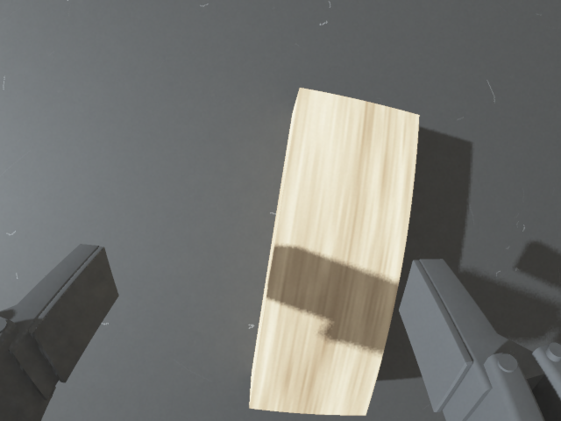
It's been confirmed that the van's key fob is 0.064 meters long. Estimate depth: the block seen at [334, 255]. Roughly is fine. About 0.13 meters.
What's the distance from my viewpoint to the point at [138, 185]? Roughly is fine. About 0.16 meters.
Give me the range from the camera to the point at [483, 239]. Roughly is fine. About 0.17 meters.
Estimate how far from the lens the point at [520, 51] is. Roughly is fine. About 0.18 meters.
